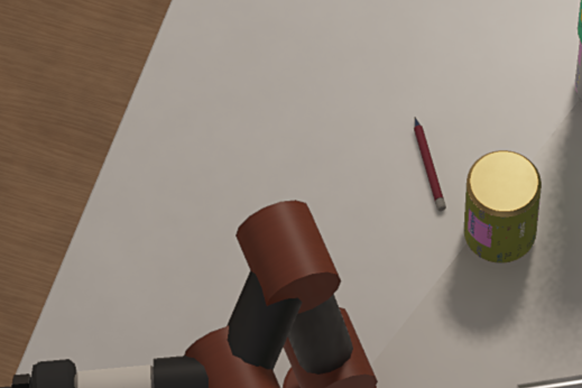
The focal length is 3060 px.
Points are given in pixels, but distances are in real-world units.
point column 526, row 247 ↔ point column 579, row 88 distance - 0.19 metres
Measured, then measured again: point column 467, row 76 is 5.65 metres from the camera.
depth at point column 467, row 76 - 5.65 metres
